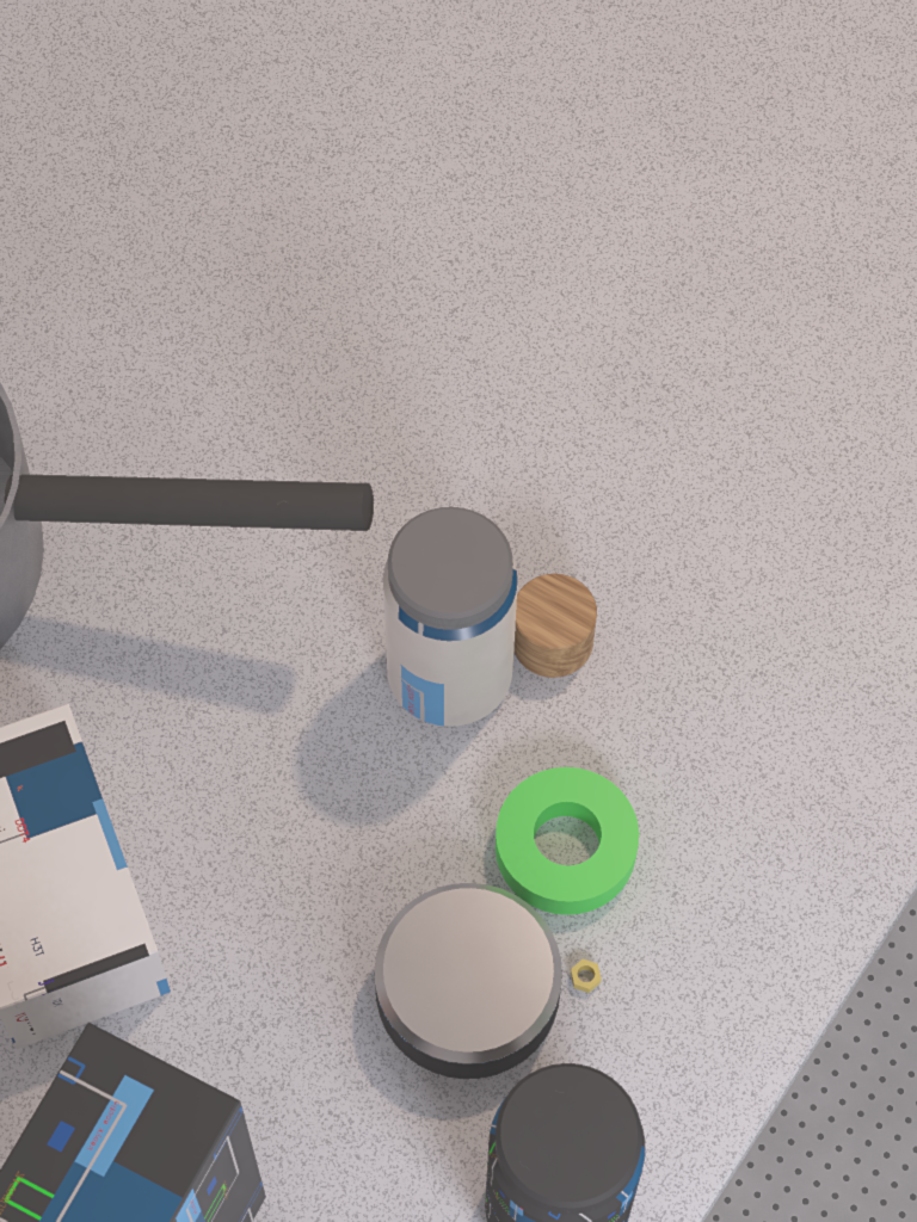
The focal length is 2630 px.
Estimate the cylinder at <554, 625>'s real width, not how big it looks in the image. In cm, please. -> 3.8
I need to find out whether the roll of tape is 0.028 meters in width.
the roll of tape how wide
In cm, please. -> 6.6
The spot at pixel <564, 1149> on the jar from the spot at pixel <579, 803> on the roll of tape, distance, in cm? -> 22.3
